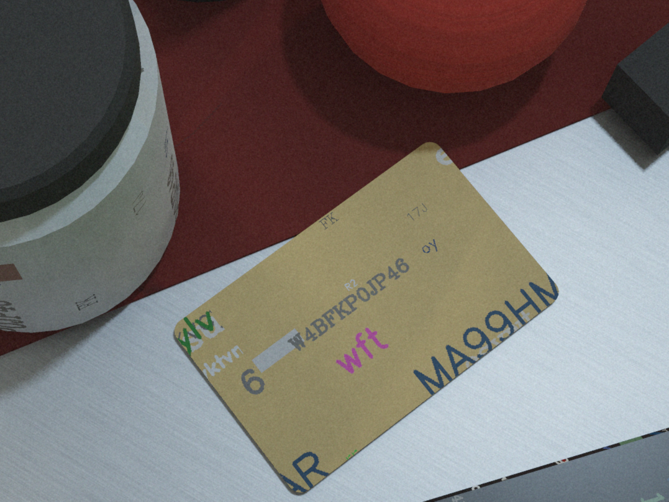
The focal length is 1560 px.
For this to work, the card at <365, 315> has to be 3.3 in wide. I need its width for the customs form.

~2.1 in

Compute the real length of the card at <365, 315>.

~3.4 in

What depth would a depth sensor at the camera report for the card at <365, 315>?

~15.7 in

